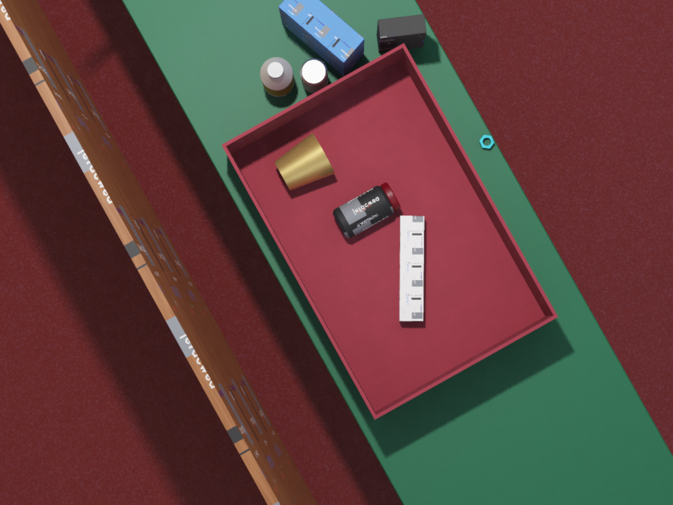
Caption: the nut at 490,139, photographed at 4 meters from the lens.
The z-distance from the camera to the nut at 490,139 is 4 meters.
